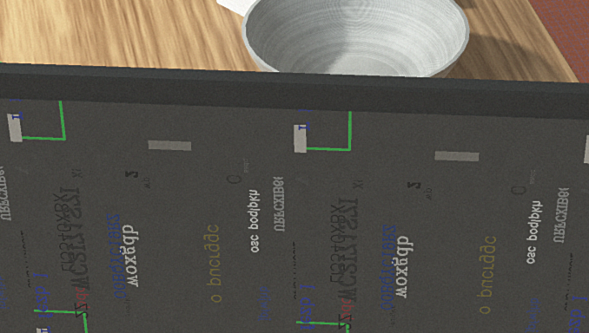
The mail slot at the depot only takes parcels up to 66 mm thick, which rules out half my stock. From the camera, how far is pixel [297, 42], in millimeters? It's roughly 1317 mm from the lens.
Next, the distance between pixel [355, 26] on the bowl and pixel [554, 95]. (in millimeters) 820 mm
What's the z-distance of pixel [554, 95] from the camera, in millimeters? The depth is 519 mm.
